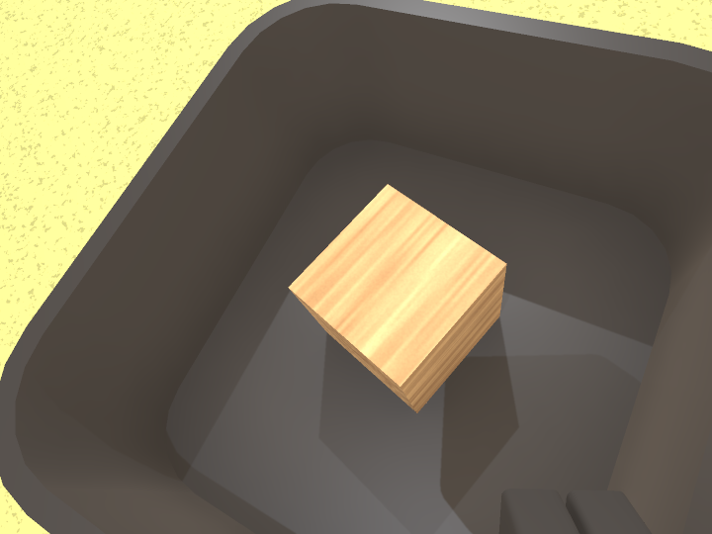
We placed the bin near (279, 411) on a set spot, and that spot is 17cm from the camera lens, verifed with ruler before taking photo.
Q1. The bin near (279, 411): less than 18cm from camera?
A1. yes

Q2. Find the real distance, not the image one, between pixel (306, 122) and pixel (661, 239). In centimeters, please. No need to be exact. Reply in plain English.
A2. I get 13cm.

